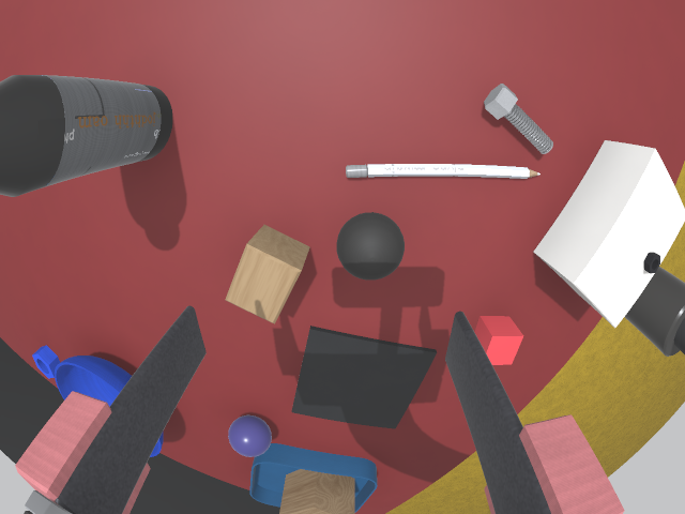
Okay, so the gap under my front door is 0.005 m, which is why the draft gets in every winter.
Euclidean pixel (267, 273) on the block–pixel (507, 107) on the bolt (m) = 0.168
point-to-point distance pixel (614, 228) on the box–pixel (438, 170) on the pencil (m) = 0.118
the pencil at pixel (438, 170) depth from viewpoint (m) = 0.177
